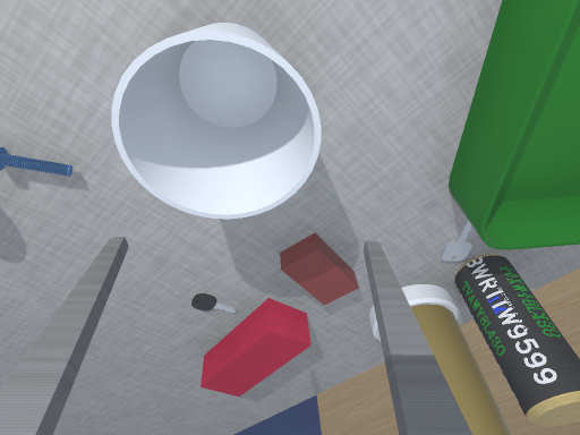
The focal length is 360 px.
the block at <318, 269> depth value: 30.8 cm.
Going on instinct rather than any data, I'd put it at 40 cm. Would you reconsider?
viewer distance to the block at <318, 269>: 30.8 cm.
